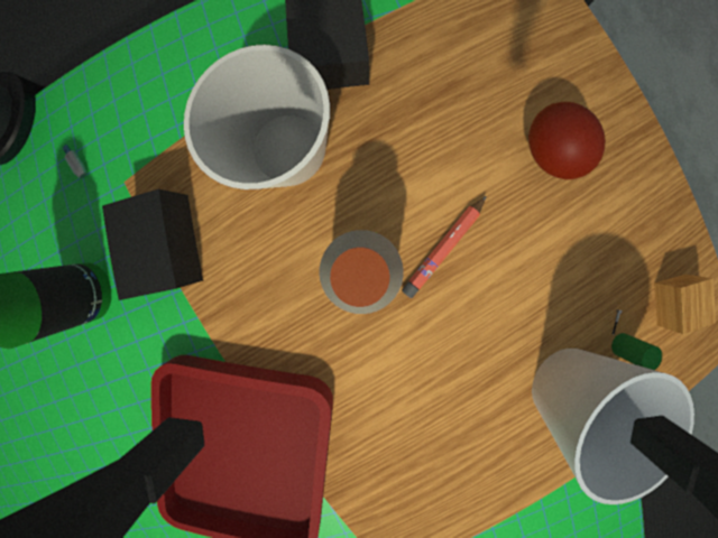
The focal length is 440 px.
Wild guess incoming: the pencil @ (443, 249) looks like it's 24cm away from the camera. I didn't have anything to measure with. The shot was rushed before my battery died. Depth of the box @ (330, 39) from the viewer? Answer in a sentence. I'd estimate 26cm.
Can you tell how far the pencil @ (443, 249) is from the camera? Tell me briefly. Depth: 31cm.
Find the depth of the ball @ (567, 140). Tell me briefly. 25.8cm from the camera.
